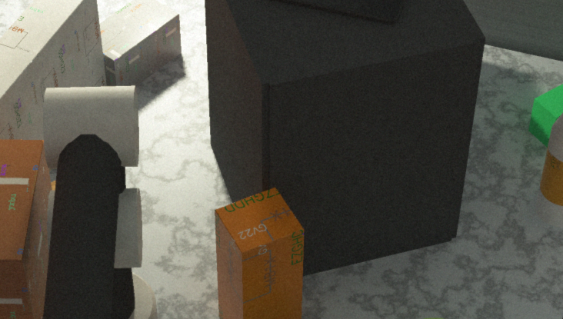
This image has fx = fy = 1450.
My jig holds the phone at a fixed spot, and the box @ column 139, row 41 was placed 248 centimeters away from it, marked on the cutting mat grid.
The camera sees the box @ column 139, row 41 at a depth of 248 centimeters.
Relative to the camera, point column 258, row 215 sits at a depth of 201 centimeters.
